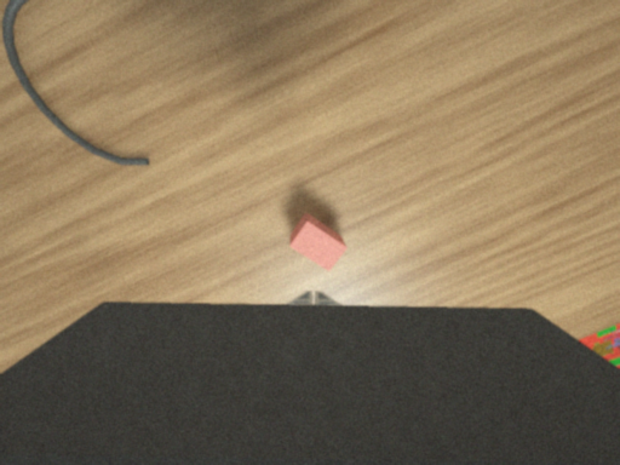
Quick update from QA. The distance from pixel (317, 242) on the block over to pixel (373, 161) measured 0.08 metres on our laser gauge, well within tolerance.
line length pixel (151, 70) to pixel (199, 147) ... 0.06 metres
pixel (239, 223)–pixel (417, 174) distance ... 0.15 metres
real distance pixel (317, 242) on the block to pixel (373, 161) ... 0.08 metres
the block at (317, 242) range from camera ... 0.23 metres
